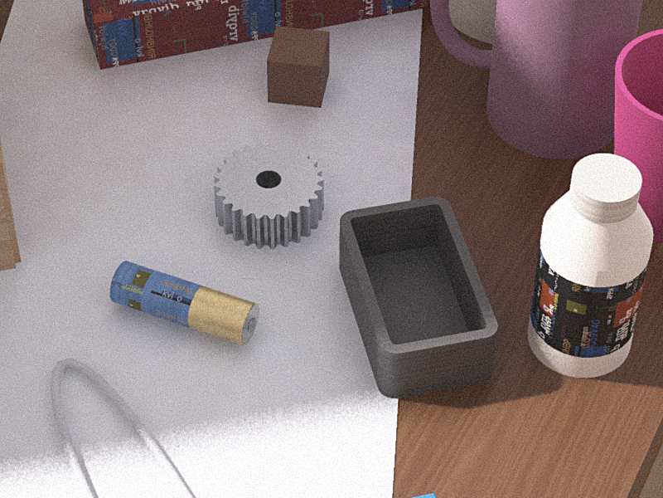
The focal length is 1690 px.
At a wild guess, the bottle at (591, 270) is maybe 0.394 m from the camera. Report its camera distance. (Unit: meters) 0.739
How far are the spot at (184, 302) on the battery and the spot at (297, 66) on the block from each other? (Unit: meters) 0.167
